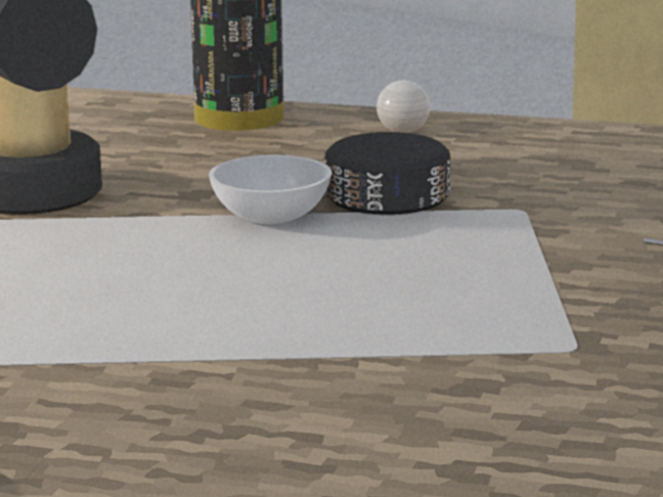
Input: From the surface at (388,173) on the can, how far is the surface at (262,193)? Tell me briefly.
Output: ~3 inches
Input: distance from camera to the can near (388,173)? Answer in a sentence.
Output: It's about 52 inches away.
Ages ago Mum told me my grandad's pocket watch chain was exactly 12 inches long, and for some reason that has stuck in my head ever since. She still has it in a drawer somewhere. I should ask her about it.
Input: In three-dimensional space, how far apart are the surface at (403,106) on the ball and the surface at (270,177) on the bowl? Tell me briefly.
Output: Straight line: 7 inches.
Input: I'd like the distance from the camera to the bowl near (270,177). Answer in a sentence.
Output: I'd estimate 53 inches.
